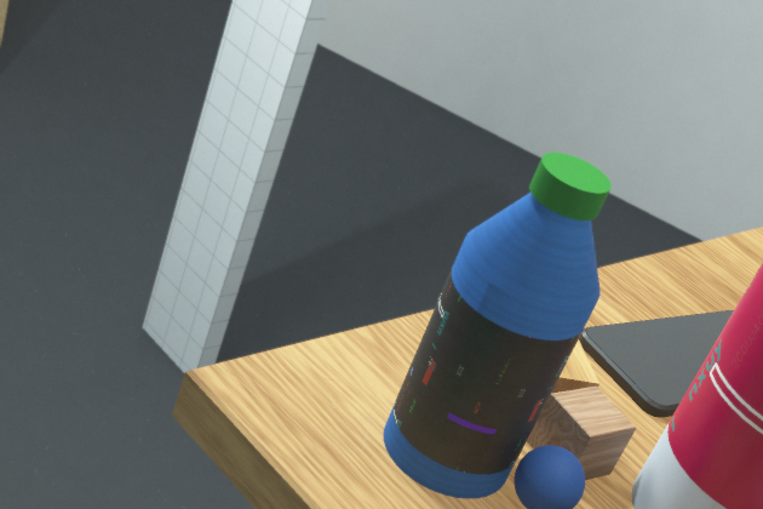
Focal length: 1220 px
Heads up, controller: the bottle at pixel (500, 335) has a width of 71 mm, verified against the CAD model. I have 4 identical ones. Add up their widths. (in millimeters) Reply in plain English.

It works out to 284 mm.

